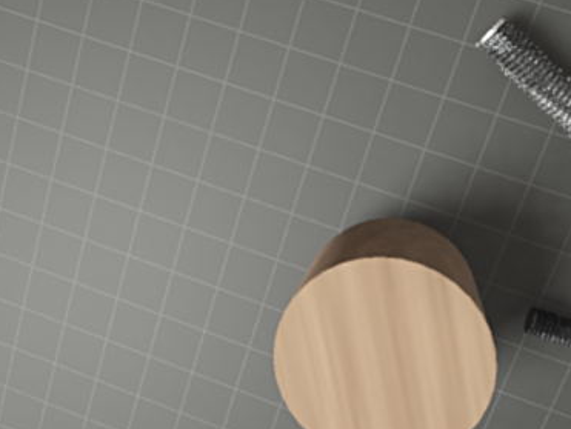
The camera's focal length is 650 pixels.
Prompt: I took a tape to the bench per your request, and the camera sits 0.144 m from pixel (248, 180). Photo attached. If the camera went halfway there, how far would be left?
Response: 0.072 m

